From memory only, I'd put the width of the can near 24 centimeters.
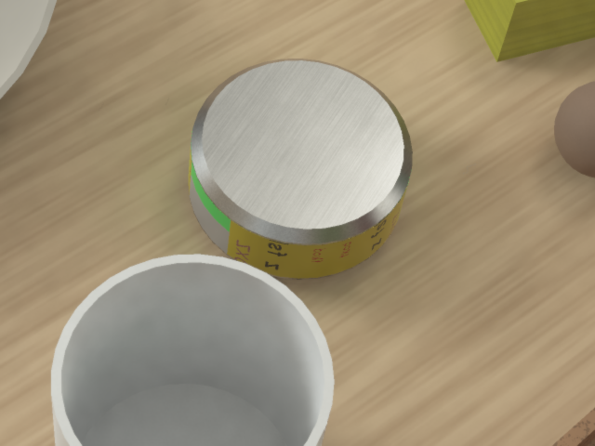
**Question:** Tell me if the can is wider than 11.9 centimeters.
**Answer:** no

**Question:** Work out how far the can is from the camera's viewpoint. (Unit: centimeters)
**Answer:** around 61 centimeters

